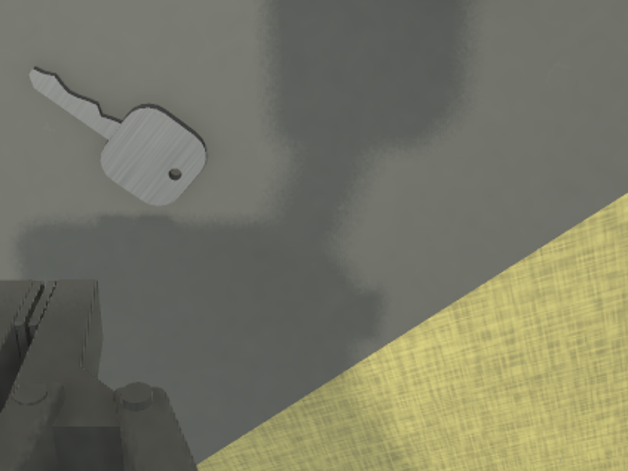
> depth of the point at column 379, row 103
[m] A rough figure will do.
0.19
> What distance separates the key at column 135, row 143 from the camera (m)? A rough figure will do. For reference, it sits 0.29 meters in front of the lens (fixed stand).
0.29
